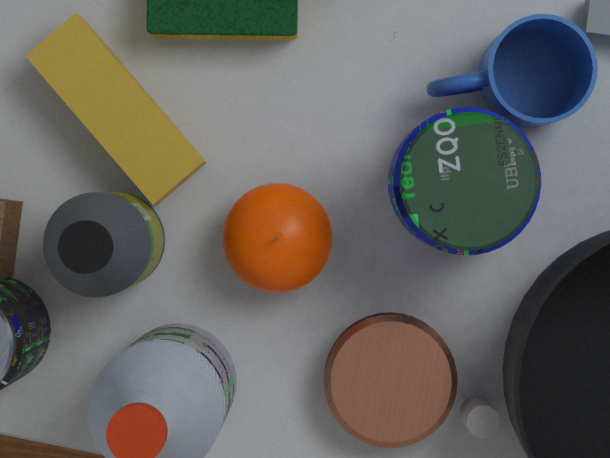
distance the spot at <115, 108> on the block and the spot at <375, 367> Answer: Around 23.2 centimetres.
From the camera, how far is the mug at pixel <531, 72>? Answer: It's roughly 133.9 centimetres from the lens.
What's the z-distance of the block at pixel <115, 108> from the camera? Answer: Depth: 130.4 centimetres.
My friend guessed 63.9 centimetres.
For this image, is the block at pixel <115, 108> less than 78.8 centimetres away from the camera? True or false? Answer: False.
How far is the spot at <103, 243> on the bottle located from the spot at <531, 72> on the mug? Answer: They're about 33.2 centimetres apart.
